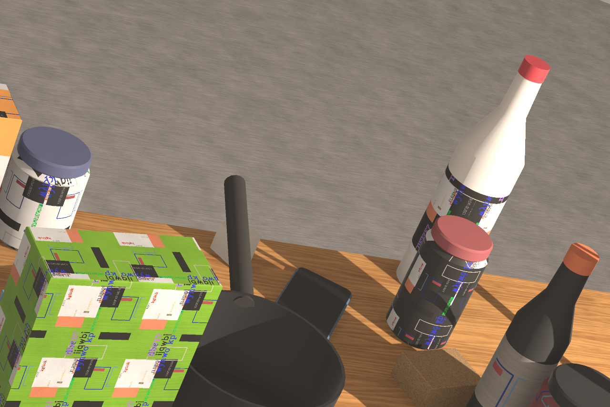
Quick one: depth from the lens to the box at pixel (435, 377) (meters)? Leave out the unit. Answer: 1.63
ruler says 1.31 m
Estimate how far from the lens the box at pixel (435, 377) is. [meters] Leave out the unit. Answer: 1.31
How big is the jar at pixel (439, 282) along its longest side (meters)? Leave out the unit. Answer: 0.12
